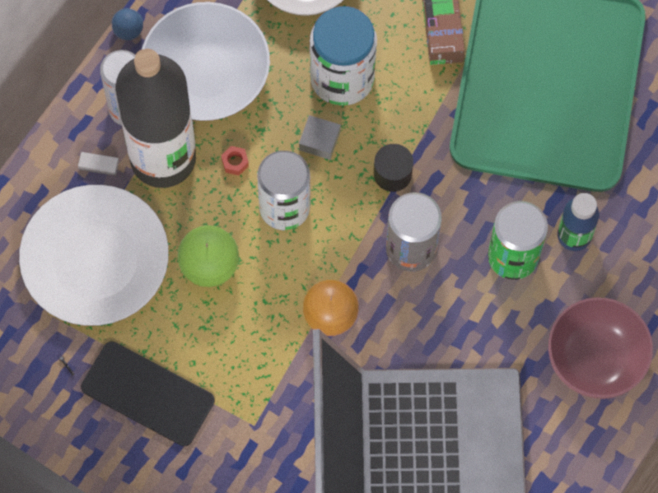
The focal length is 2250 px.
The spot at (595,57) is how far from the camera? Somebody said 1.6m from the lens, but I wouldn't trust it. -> 3.01m
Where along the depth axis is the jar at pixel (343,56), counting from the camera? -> 2.86m
